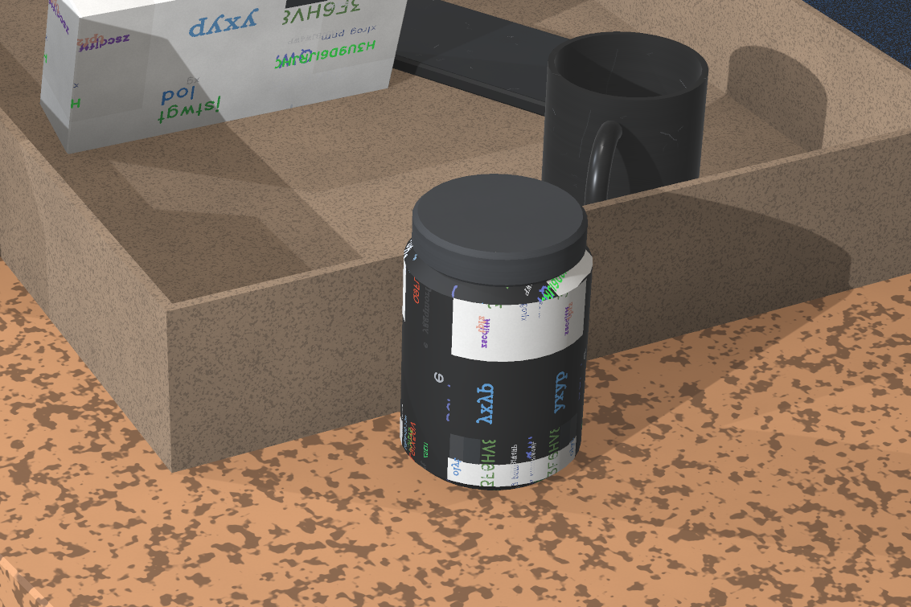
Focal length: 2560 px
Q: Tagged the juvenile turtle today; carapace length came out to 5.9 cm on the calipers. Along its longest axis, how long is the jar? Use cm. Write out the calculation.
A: Depth ~ 101.5 cm
Opposite edges: (491, 490), (500, 173)
Apparent span = sqrt((500 - 491)**2 + (490 - 173)**2) = 317 px
Actual span = depth * apparent span / focal length = 101.5 * 317 / 2560 = 12.6 cm
